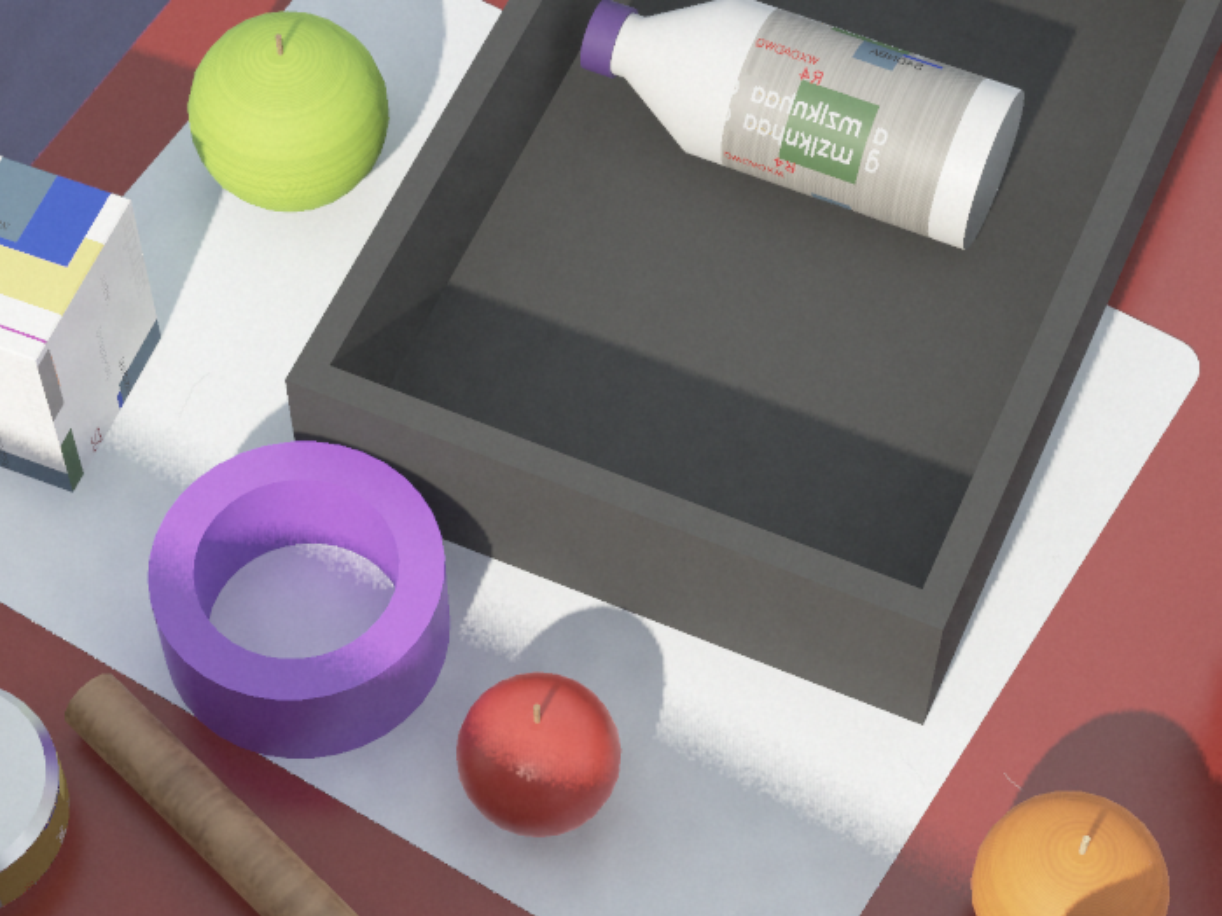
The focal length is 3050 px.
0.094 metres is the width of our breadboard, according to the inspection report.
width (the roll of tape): 0.107 metres
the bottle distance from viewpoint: 1.204 metres
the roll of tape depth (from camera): 1.162 metres
